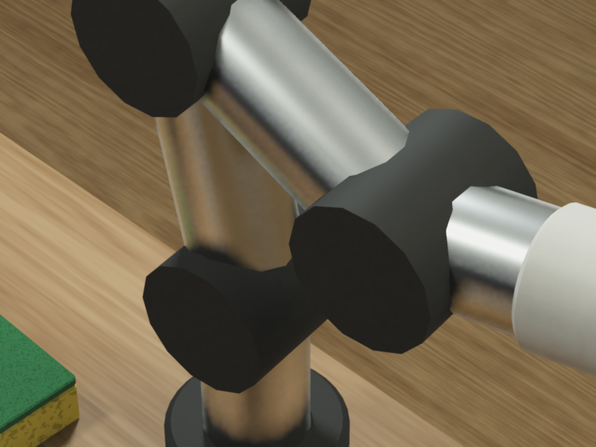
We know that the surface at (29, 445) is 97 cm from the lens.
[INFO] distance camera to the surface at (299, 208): 88.4 cm
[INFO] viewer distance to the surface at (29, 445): 97 cm
